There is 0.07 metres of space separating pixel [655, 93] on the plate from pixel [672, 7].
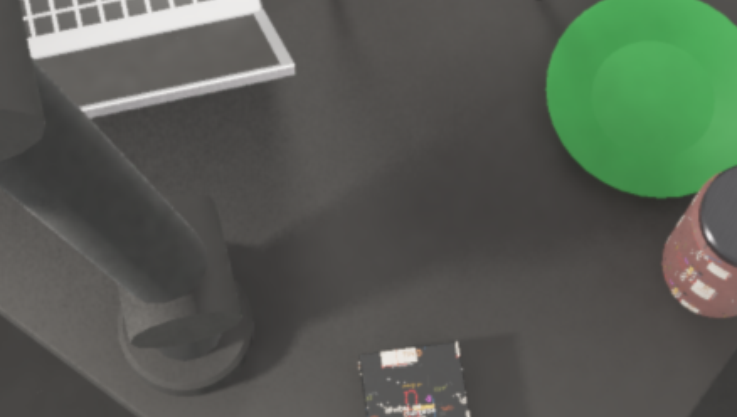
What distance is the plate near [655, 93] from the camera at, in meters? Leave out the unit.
1.56
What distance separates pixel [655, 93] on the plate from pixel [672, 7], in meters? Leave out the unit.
0.07
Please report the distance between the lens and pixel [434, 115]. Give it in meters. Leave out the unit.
1.55
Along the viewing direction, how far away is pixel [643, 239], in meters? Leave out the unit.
1.53
